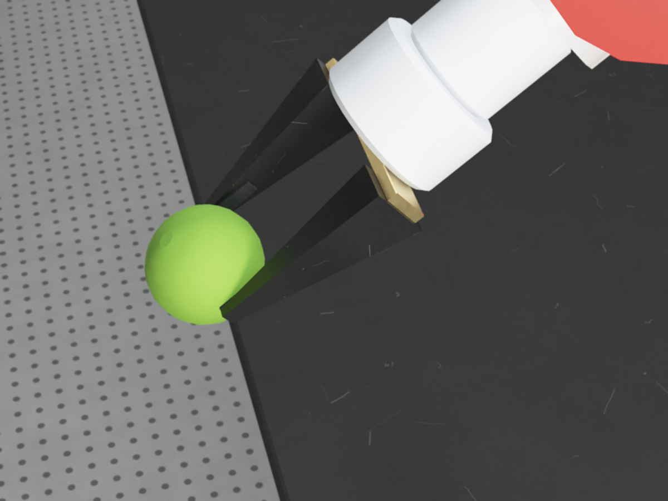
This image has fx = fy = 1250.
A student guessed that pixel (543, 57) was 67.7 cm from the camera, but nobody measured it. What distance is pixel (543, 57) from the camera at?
It's roughly 55.8 cm from the lens.
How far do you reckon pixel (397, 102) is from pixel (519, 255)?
I get 39.5 cm.
